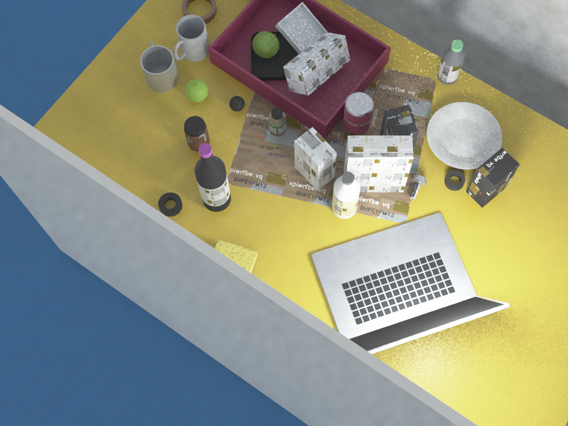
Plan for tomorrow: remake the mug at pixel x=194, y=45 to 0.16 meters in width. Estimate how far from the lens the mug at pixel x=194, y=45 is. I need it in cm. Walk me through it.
Actual span ≈ 8.1 cm
Opposite edges: (178, 36), (207, 39)
Span in the image = √((207 − 178)² + (39 − 36)²) = 29 px
Focal length ≈ 850 px
Depth = focal length × actual span ÷ span in the image = 850 × 8.1 ÷ 29 = 237.4 cm
